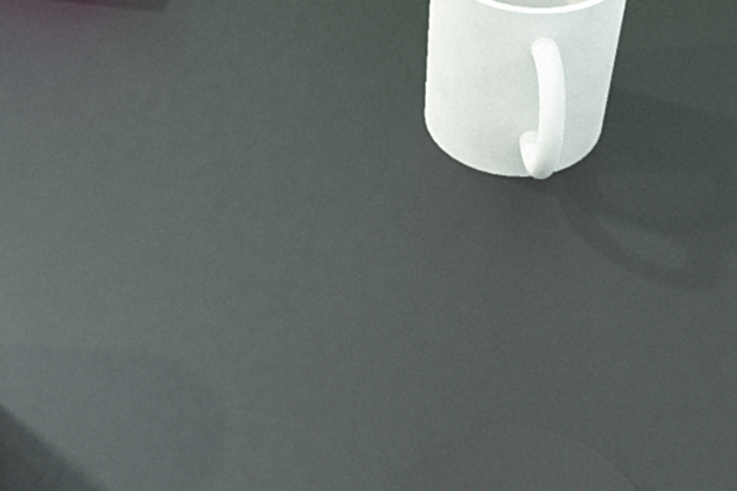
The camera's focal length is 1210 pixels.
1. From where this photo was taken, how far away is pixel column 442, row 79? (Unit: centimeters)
~53.2 centimetres.
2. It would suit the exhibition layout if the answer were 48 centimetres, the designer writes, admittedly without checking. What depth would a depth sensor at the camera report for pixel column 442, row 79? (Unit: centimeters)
~53.2 centimetres.
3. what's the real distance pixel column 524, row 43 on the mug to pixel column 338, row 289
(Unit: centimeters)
~12.5 centimetres.
